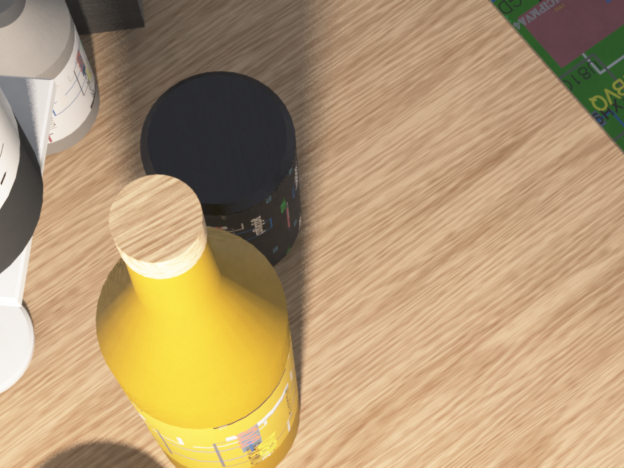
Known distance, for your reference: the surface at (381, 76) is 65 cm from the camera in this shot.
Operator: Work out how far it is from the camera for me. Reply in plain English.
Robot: Depth: 65 cm.
